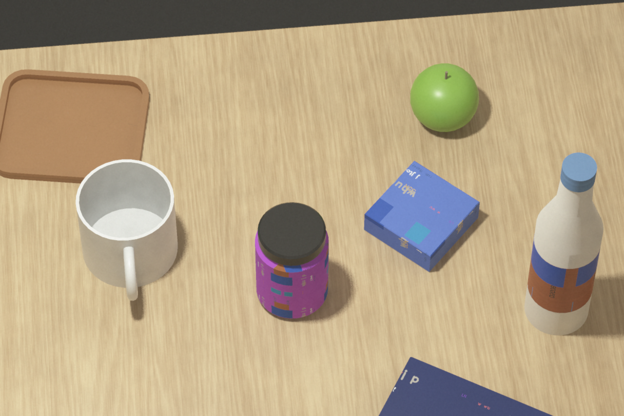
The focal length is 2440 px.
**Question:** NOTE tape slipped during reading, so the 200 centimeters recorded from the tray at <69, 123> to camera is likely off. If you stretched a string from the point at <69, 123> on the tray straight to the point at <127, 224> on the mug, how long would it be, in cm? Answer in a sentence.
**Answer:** The distance from the point at <69, 123> on the tray to the point at <127, 224> on the mug is 13 centimetres.

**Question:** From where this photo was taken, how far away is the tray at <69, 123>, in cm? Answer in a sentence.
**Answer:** The range from the camera to the tray at <69, 123> is 240 centimetres.

